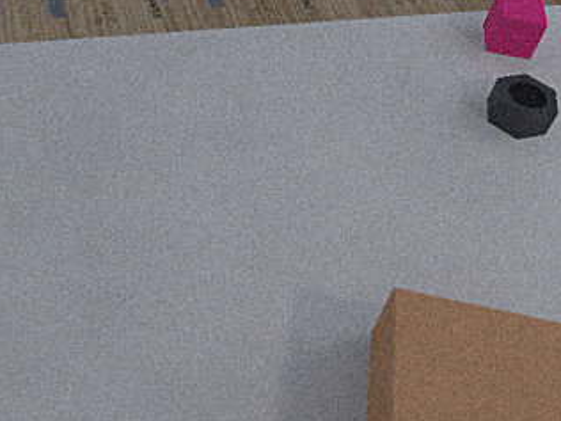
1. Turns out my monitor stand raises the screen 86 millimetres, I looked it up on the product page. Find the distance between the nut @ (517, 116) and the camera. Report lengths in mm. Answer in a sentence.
The depth is 349 millimetres.
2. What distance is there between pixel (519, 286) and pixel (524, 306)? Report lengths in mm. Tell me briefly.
Somewhere around 8 millimetres.
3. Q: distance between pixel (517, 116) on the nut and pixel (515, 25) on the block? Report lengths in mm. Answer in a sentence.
My estimate is 56 millimetres.
